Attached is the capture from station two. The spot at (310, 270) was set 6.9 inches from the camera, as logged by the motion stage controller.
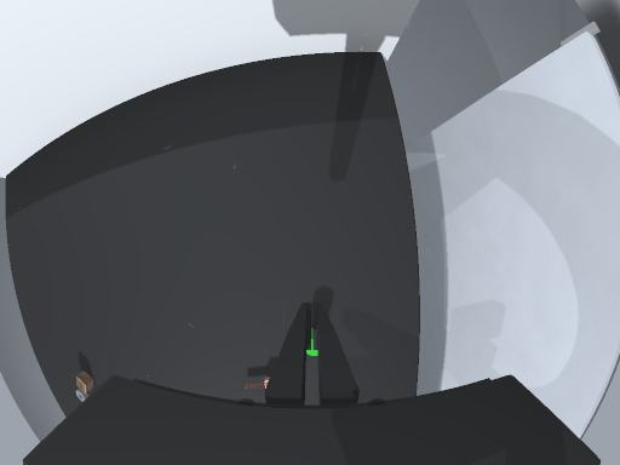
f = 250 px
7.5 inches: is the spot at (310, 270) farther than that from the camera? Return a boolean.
False

